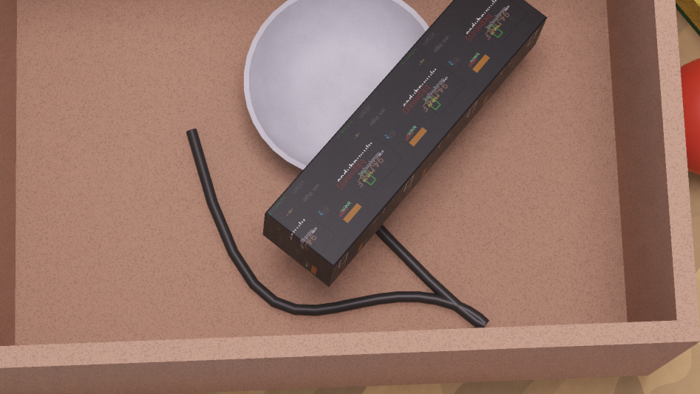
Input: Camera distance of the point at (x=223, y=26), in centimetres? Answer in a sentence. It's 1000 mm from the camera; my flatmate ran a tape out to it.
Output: The range from the camera to the point at (x=223, y=26) is 100 cm.
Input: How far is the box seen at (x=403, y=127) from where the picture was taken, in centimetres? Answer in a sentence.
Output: Seen from the camera, the box seen at (x=403, y=127) lies at a depth of 90.1 cm.
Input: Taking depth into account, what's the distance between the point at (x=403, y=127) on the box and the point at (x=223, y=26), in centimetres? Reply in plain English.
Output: Straight-line distance, the point at (x=403, y=127) on the box to the point at (x=223, y=26): 15.8 cm.
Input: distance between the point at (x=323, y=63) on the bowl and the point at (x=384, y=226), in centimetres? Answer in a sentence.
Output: In the real scene, the point at (x=323, y=63) on the bowl and the point at (x=384, y=226) are separated by 10.5 cm, point to point.
